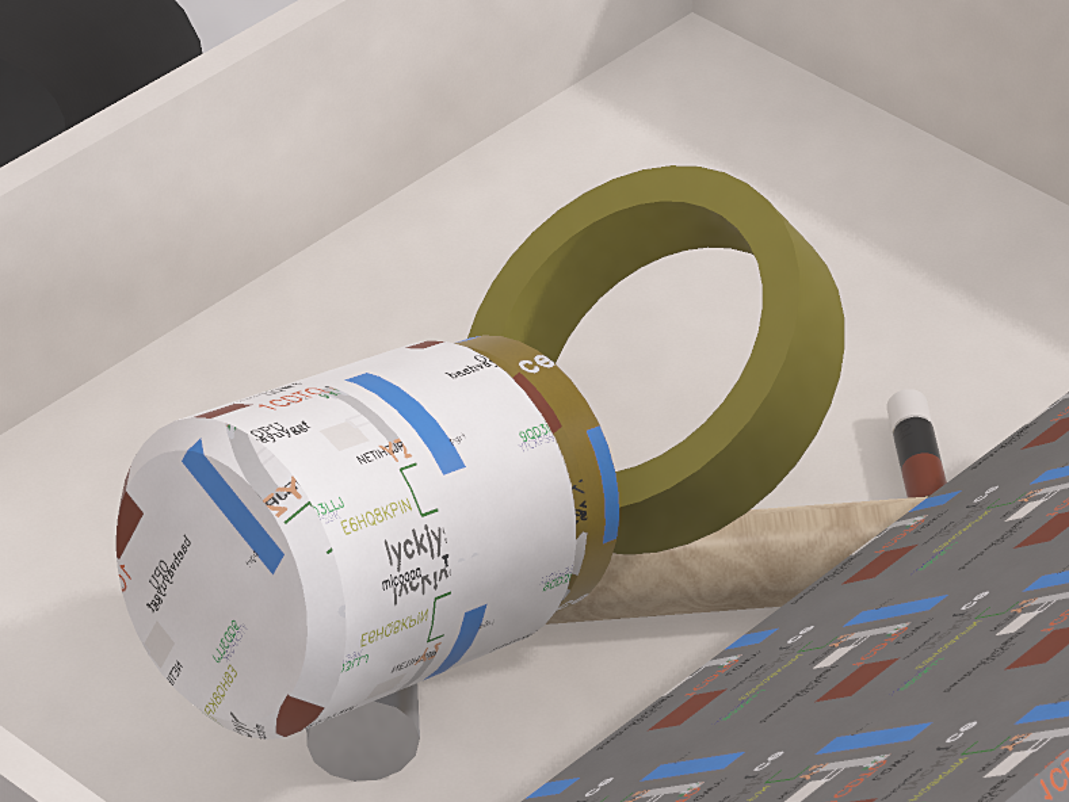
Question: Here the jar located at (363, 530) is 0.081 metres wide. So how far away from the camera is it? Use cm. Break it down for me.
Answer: Actual size = 8.1 cm (from the question)
Edge pixels: (306, 378), (429, 676)
Size in pixels = √((429 - 306)² + (676 - 378)²) = 322 px
Focal length ≈ 4010 px
Distance = focal length · actual size / size in pixels = 4010 · 8.1 / 322 = 100.9 cm
